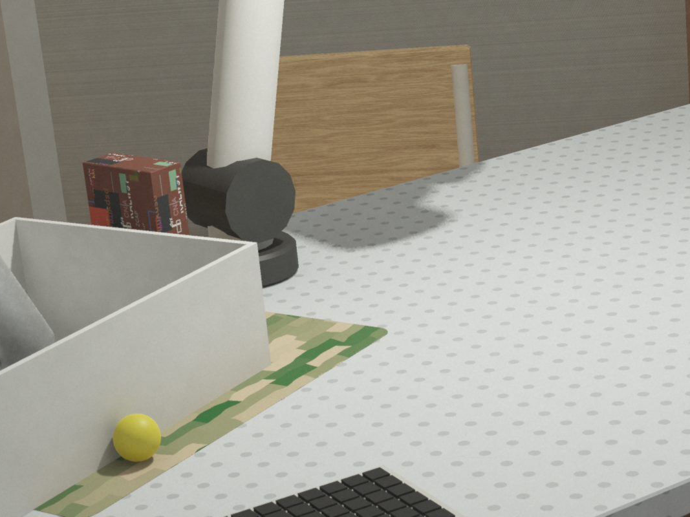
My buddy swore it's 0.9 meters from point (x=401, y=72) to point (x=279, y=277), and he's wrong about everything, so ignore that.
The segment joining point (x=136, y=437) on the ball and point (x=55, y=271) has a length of 0.4 meters.
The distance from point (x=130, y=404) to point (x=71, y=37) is 3.4 meters.
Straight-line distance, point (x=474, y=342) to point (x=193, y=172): 0.4 meters.
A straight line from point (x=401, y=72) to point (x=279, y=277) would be 1.3 meters long.
